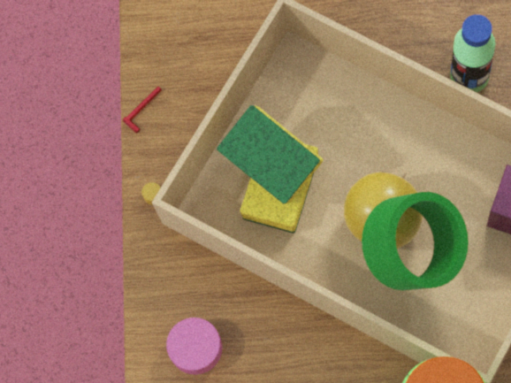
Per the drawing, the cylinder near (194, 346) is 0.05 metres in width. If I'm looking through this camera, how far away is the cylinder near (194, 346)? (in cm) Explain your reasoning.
Real size = 5.0 cm (from the question)
Edges: (174, 325), (214, 365)
Size in the image = √((214 − 174)² + (365 − 325)²) = 57 px
Focal length ≈ 1440 px
Depth = focal length × real size ÷ size in the image = 1440 × 5.0 ÷ 57 = 126.3 cm
